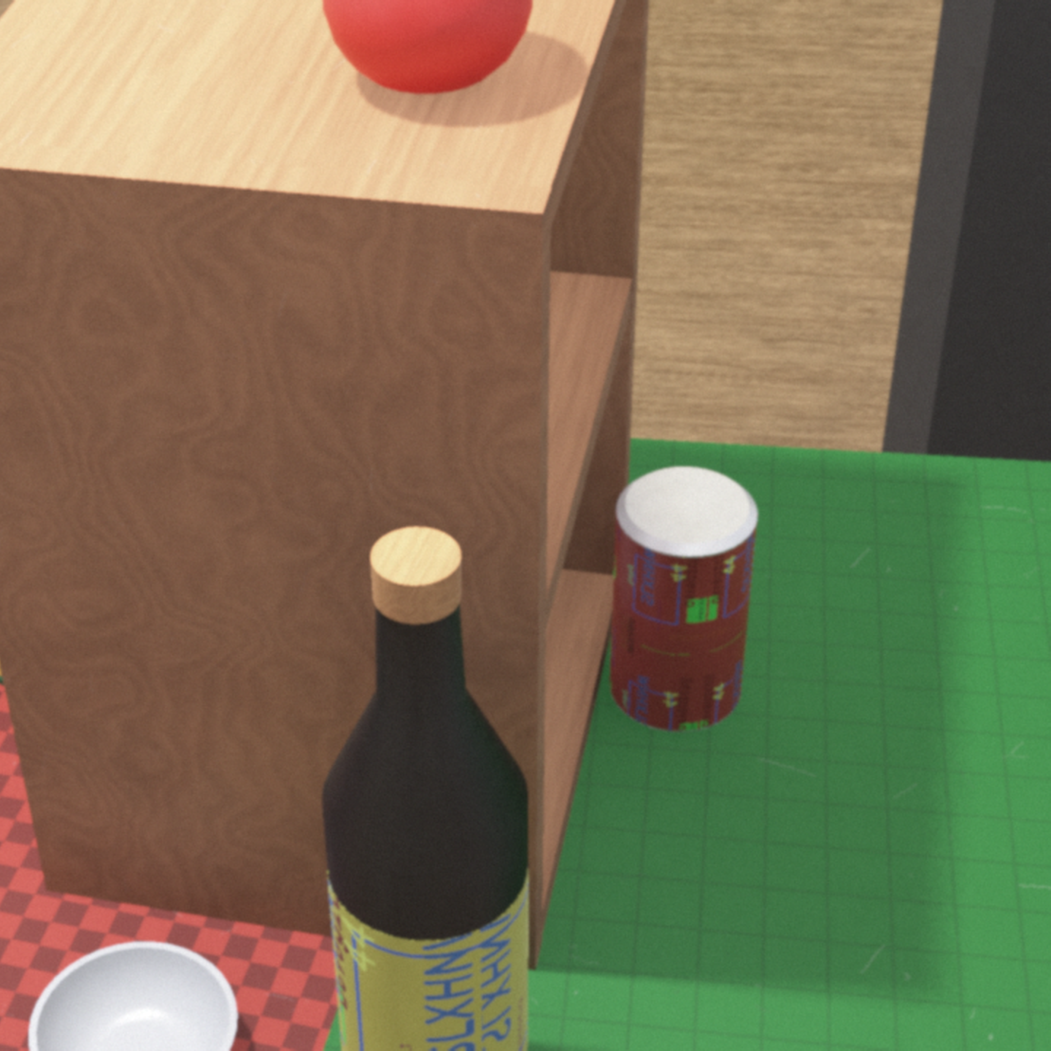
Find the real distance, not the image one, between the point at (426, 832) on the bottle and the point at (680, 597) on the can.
29.3 cm
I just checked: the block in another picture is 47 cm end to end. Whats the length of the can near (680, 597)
13.3 cm
